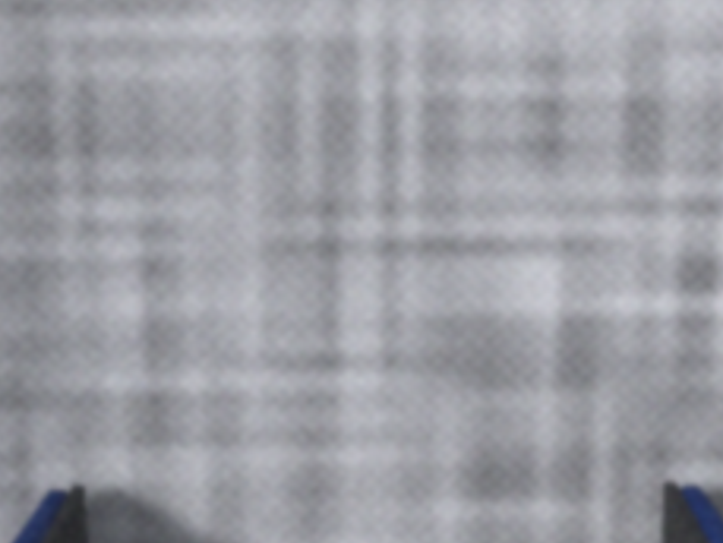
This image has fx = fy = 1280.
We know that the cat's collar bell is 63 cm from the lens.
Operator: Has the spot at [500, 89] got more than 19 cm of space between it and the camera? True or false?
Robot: False
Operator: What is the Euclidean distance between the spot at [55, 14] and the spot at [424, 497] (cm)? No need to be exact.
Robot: 8 cm
